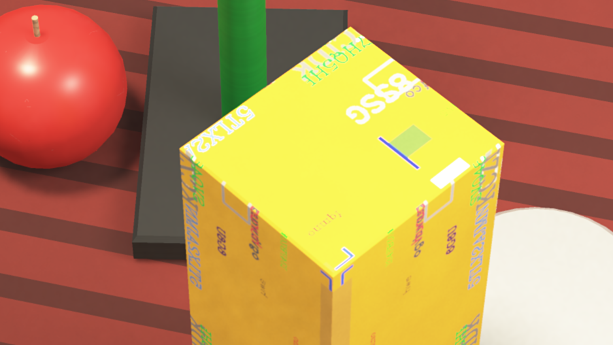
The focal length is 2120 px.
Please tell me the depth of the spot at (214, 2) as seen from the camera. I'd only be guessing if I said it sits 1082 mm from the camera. 952 mm
